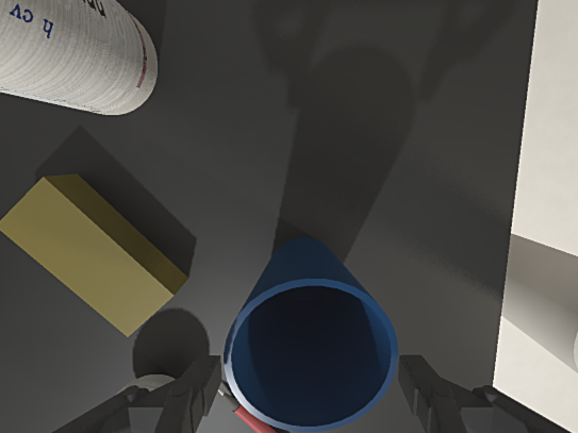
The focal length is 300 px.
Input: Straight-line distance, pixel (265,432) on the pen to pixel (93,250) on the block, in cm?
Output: 18.8 centimetres.
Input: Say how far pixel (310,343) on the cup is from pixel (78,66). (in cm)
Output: 17.8 centimetres.
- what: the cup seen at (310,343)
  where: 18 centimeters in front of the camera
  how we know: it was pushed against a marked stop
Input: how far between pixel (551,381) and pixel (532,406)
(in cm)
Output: 14.2 centimetres.
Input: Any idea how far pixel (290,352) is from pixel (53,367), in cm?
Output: 19.7 centimetres.
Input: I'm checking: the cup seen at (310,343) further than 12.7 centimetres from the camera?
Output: Yes.
